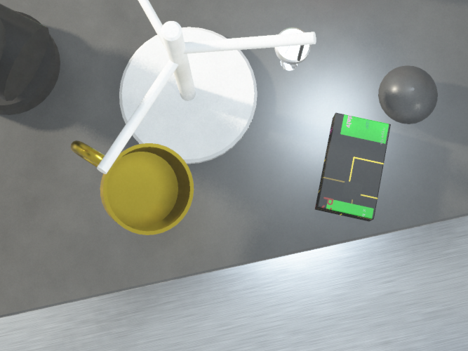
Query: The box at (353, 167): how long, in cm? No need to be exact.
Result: 9
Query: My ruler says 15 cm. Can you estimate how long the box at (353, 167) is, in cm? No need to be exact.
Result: 15
